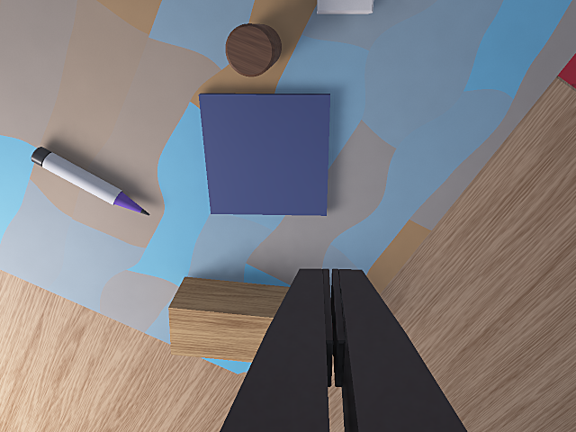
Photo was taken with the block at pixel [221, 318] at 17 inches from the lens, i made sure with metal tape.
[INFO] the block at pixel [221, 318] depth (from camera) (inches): 17
